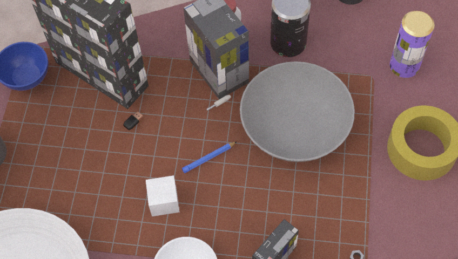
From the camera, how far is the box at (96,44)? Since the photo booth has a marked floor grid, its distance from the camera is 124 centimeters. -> 124 centimeters
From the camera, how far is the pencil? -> roughly 133 centimeters
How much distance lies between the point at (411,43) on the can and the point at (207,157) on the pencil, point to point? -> roughly 40 centimeters
